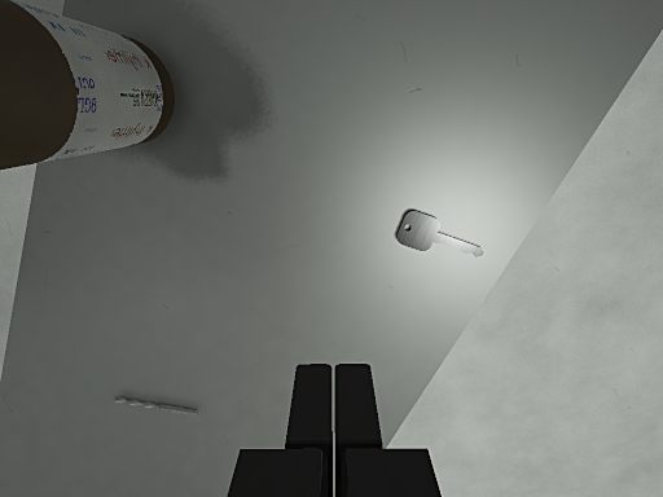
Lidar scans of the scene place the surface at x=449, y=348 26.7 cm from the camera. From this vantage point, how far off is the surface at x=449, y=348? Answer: It's 26.7 cm, as stated.
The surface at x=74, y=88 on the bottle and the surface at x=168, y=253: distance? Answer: I get 12.8 cm.
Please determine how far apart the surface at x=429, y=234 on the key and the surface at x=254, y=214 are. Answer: I get 10.8 cm.
